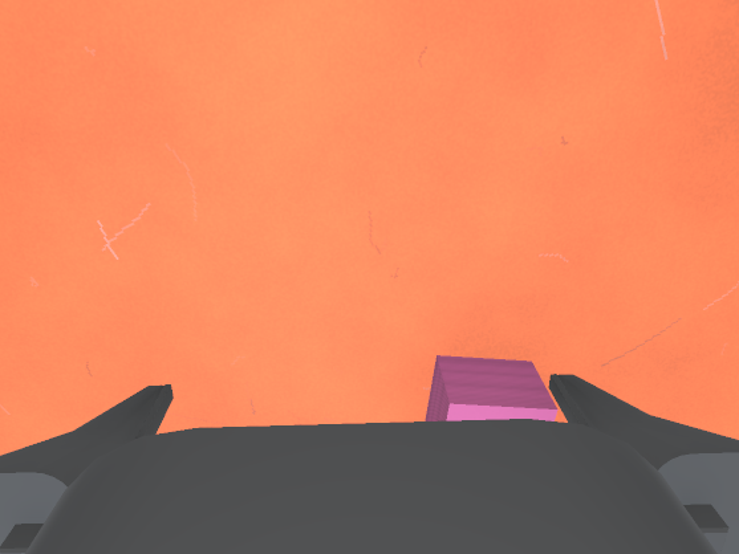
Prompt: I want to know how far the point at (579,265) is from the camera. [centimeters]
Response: 13.7

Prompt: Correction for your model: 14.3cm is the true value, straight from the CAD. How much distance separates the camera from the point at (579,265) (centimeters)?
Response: 14.3

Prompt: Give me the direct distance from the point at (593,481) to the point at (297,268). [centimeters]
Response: 8.7

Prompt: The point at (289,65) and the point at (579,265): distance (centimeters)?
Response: 8.6

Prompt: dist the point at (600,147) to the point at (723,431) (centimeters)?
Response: 10

